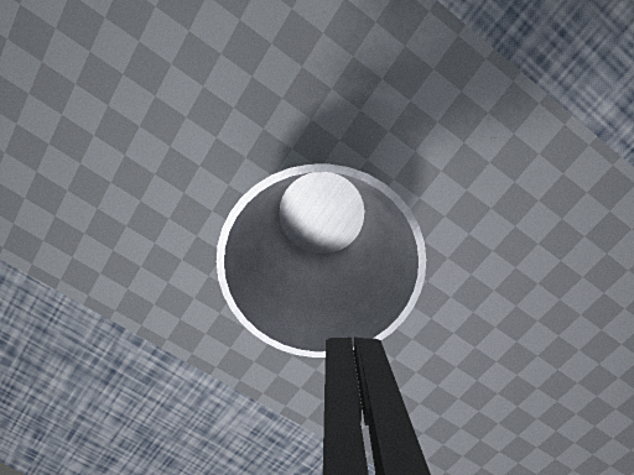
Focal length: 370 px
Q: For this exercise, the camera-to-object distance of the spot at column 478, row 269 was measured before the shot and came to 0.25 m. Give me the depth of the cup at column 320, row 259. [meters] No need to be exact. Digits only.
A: 0.24
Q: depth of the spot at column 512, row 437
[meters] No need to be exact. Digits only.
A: 0.3
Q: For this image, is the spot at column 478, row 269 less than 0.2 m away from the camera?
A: no
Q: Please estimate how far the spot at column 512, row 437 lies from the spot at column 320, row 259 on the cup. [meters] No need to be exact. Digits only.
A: 0.22
